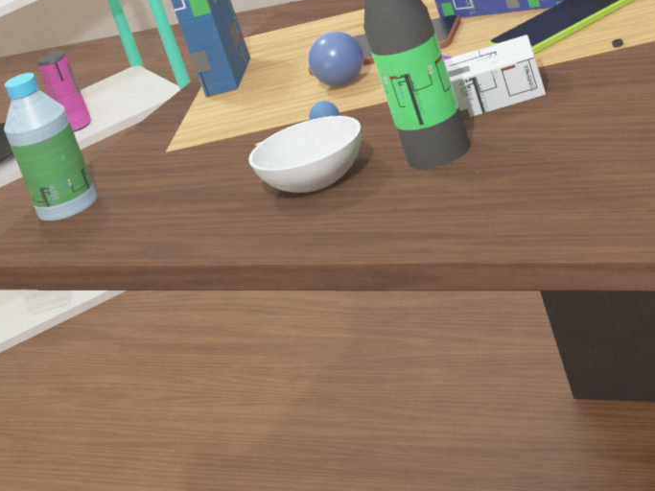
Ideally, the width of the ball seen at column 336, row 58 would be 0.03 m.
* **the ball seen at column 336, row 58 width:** 0.06 m
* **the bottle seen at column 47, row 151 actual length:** 0.15 m
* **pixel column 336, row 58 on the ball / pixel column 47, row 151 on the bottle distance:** 0.31 m
